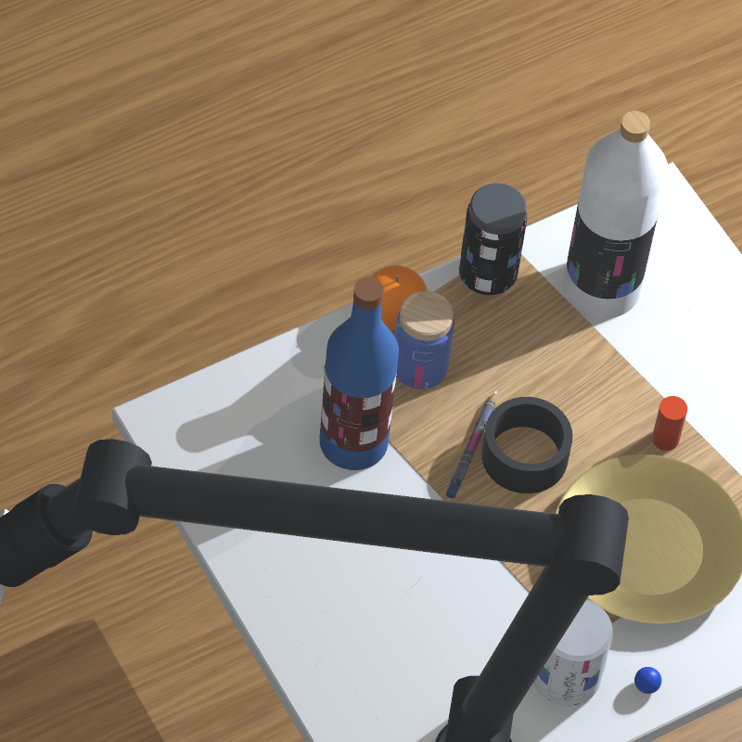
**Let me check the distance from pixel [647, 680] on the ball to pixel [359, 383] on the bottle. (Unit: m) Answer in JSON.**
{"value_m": 0.43}

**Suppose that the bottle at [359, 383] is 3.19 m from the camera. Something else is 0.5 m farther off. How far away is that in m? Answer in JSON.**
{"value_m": 3.69}

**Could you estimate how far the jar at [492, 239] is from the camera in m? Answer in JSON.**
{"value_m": 3.35}

